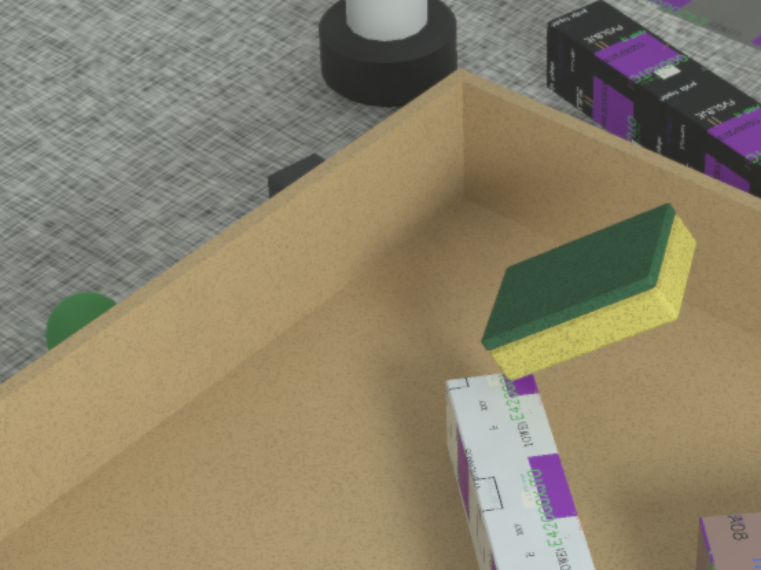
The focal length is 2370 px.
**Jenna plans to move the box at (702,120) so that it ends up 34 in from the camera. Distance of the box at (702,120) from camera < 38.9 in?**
no

